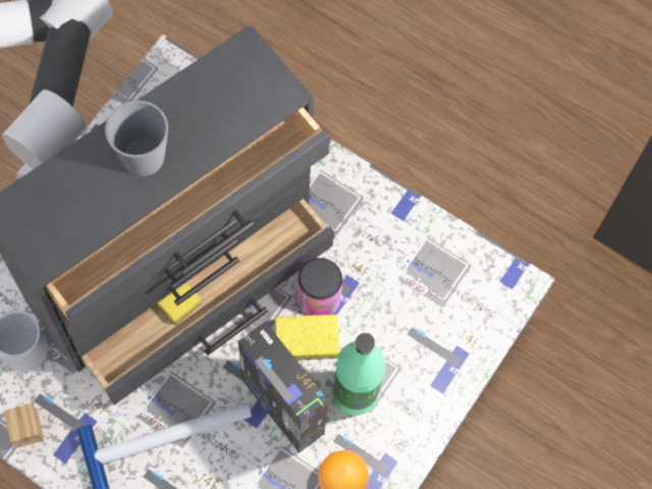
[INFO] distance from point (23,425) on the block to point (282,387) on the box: 0.45 meters
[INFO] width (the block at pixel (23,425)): 0.05 meters
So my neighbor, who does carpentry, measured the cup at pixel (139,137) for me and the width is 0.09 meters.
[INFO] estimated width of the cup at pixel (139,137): 0.09 meters
